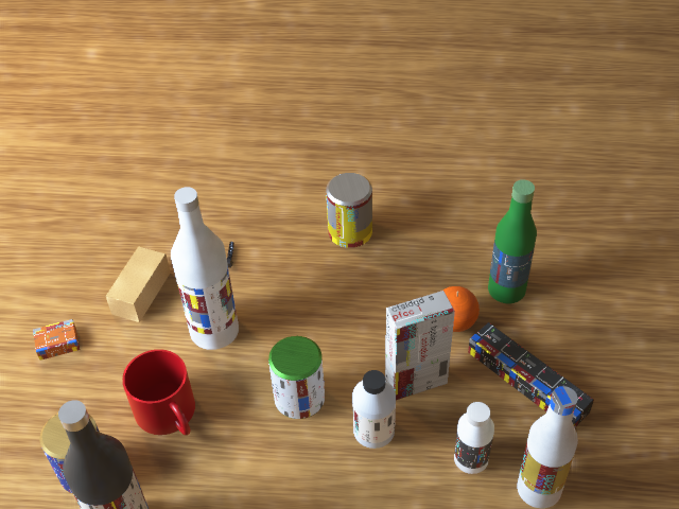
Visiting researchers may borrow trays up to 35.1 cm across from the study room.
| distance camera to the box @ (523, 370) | 139.8 cm |
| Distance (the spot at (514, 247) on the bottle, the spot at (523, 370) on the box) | 18 cm |
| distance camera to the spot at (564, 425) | 116.4 cm |
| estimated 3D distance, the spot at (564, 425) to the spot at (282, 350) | 40 cm |
